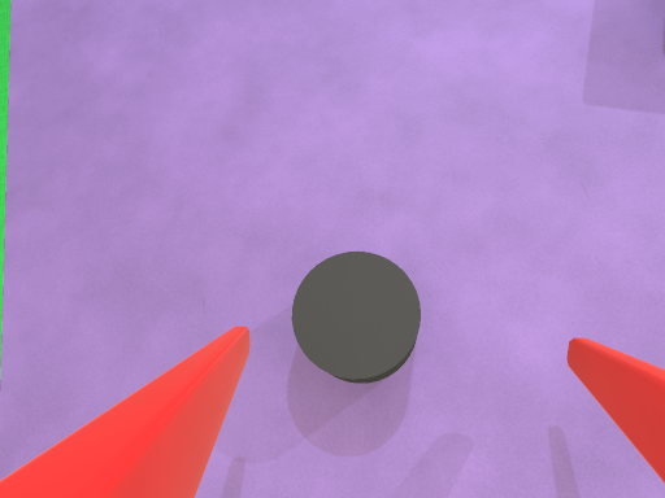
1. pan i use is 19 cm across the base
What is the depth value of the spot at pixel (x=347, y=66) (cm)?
21.8 cm or so.
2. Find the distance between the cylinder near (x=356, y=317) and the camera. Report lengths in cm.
The cylinder near (x=356, y=317) sits about 14.9 cm away.
